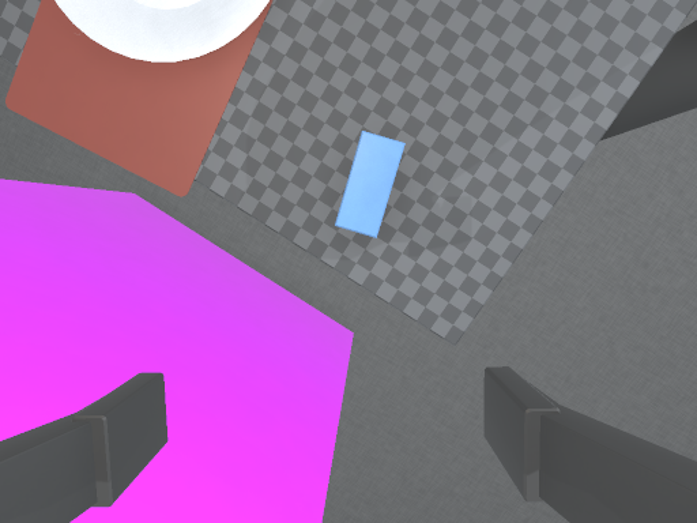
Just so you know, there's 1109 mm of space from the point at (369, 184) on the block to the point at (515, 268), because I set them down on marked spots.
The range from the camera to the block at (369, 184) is 348 mm.
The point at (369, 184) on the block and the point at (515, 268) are 1109 mm apart.
